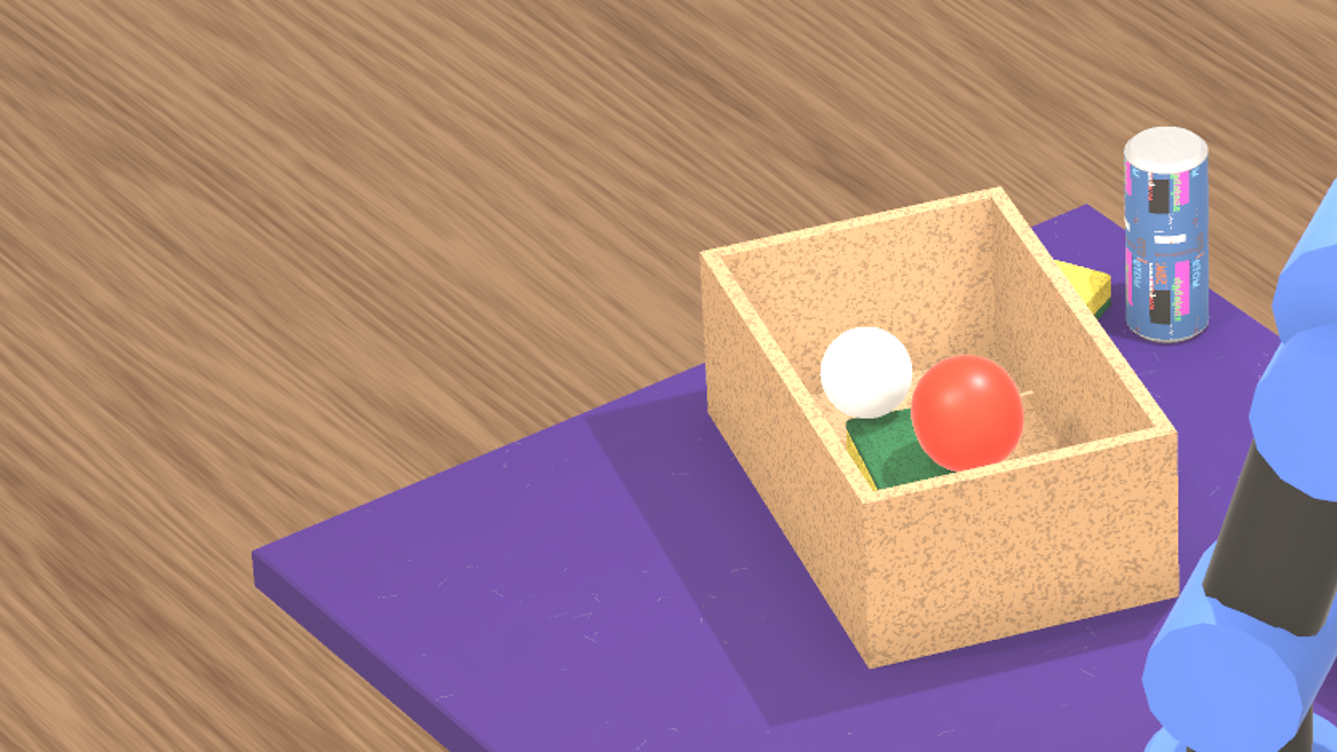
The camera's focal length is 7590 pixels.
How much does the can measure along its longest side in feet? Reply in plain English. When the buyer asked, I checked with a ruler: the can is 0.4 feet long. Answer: The longest visible dimension of the can is 0.4 feet.
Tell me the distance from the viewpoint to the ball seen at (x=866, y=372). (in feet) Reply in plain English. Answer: The distance from the camera to the ball seen at (x=866, y=372) is 13.3 feet.
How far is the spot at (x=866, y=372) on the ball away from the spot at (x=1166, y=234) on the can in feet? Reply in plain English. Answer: The direct distance between the spot at (x=866, y=372) on the ball and the spot at (x=1166, y=234) on the can works out to 0.7 feet.
